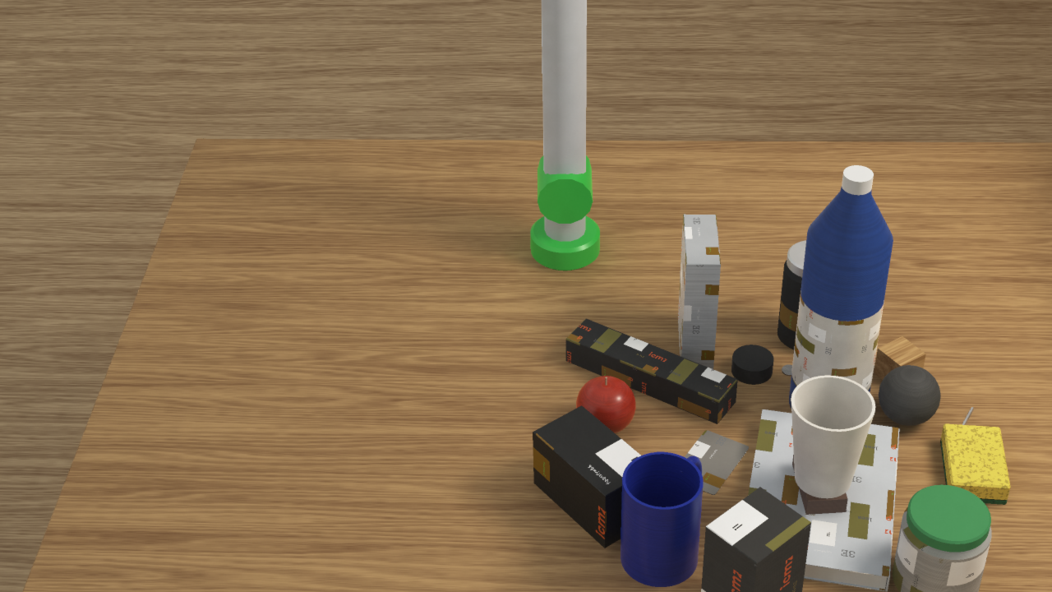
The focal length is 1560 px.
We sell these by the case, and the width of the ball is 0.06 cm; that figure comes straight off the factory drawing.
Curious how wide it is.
0.06 cm can't be right. It looks like about 0.06 m.
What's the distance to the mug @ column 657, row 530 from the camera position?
1.51 m.
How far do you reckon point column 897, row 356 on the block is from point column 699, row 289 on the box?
0.24 m.
